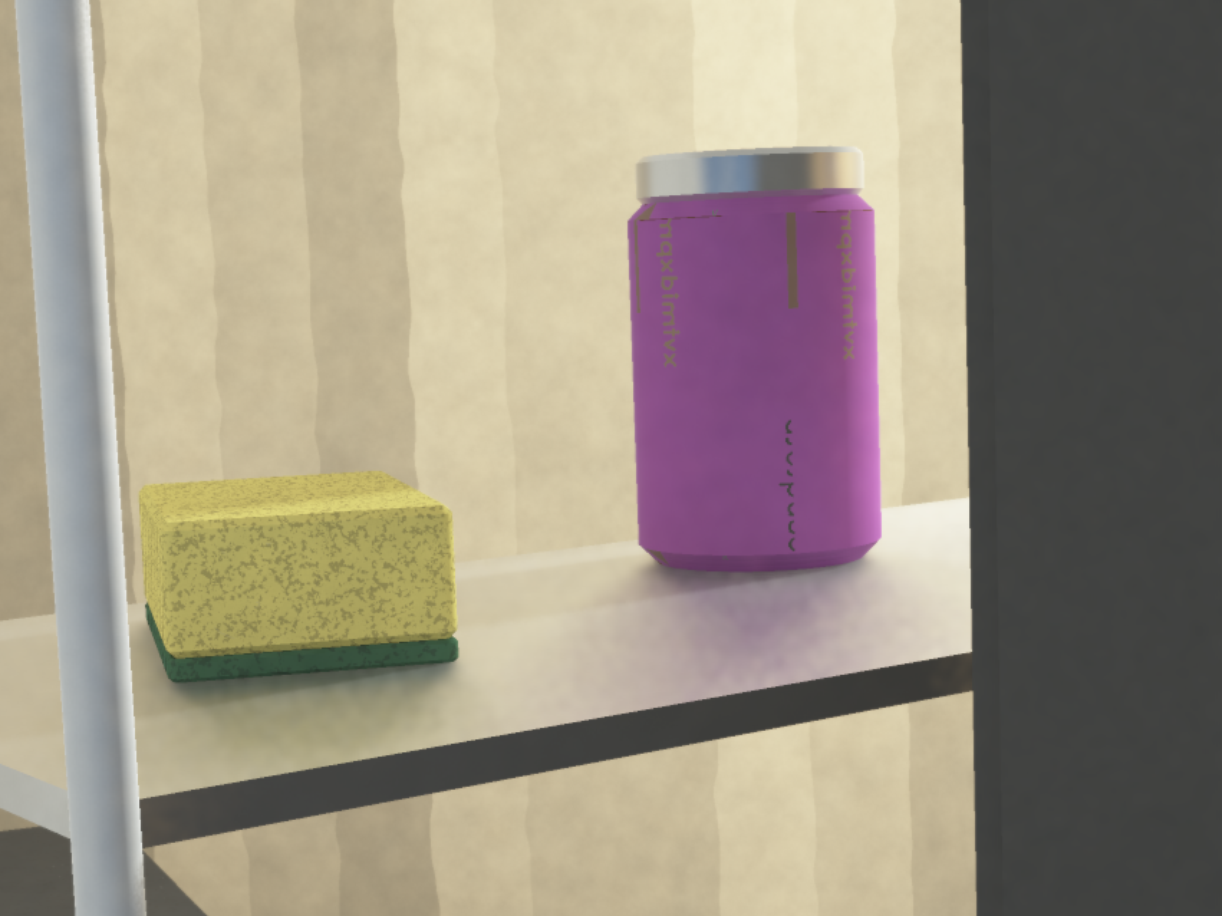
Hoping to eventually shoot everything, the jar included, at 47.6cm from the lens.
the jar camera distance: 72.7cm
